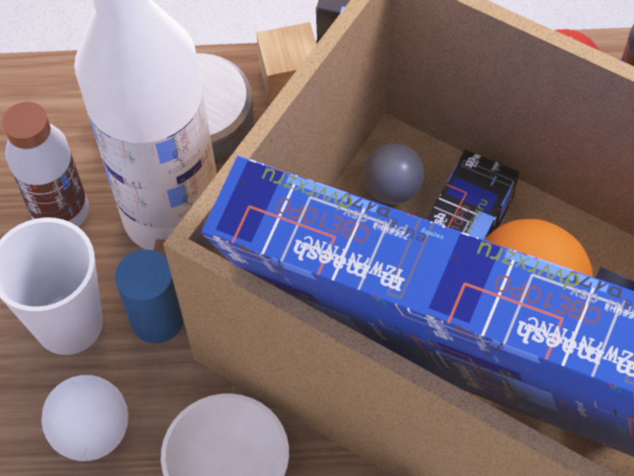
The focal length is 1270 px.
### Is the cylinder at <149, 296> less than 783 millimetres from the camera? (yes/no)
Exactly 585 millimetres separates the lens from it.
Yes.

